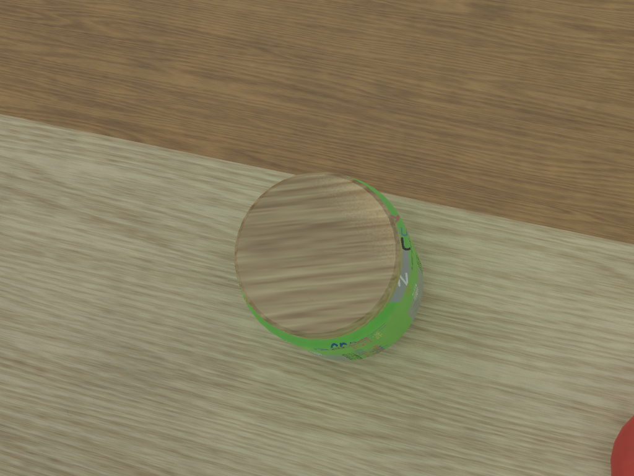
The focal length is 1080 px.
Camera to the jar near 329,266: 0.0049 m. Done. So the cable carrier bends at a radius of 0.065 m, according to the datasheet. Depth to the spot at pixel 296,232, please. 0.517 m
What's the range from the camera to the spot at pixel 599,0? 1.317 m
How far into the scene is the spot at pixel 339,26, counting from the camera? 1.368 m
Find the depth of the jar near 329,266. I think there's been a mix-up: it looks like 0.511 m, not 0.0049 m.
